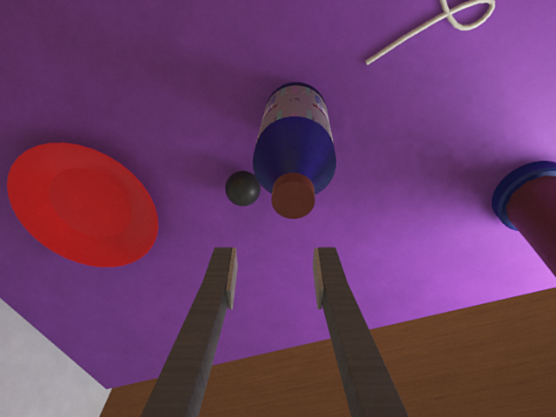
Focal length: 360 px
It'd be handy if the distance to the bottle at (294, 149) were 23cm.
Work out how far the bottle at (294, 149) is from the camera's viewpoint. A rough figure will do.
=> Approximately 26cm
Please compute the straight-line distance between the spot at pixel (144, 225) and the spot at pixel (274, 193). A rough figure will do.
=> Approximately 30cm
